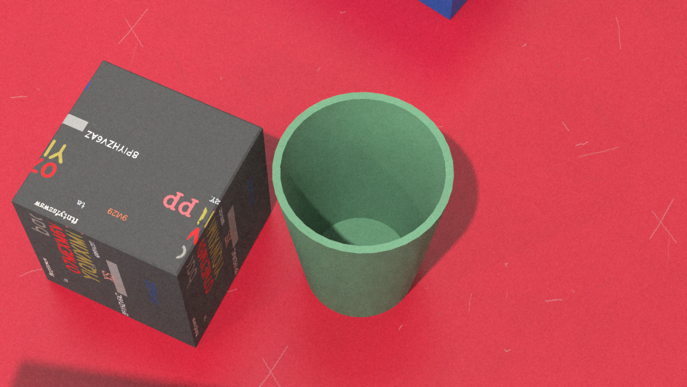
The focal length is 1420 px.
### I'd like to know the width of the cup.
I'd estimate 6.5 cm.

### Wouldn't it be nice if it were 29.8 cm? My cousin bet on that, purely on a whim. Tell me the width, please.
The cup: about 6.5 cm.

